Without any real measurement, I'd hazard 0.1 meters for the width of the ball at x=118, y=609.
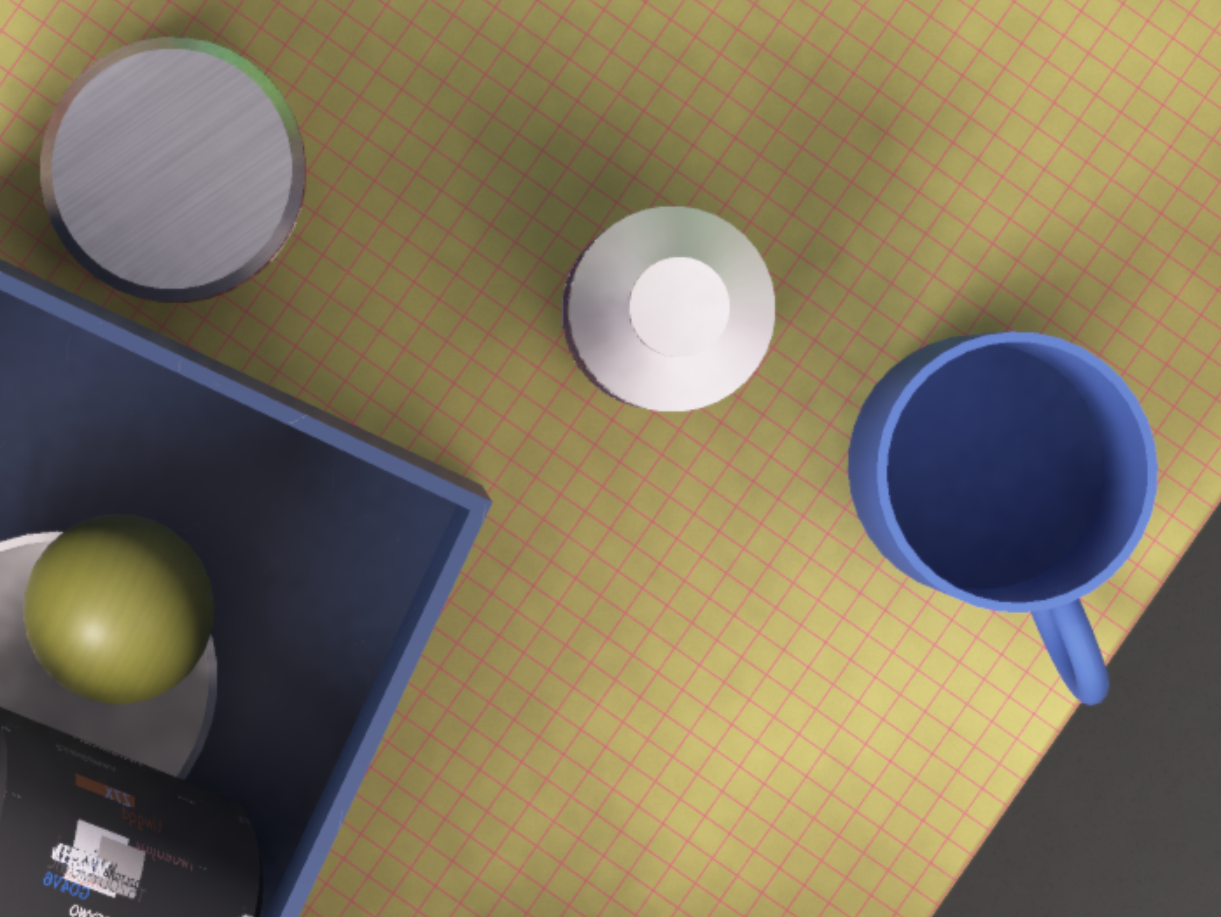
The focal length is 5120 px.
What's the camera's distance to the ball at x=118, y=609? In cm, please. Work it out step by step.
Real size ≈ 5.7 cm
Opposite edges: (23, 609), (212, 609)
Size in the image = 212 − 23 = 189 px
Depth = focal length × real size ÷ size in the image = 5120 × 5.7 ÷ 189 = 154.4 cm
